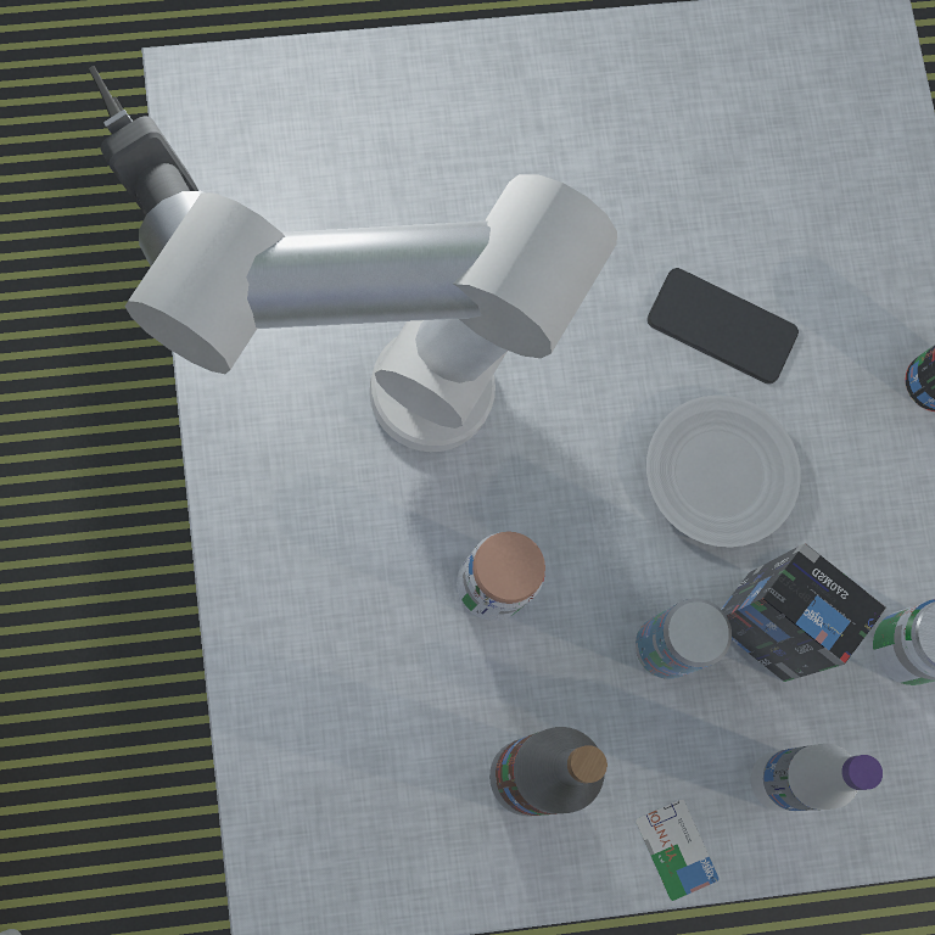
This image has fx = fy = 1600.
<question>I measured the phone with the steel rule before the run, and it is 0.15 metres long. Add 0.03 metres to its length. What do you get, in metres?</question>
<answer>0.18 metres</answer>
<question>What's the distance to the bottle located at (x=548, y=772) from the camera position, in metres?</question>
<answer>1.37 metres</answer>
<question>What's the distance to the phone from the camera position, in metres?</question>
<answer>1.7 metres</answer>
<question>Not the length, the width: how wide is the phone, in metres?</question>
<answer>0.07 metres</answer>
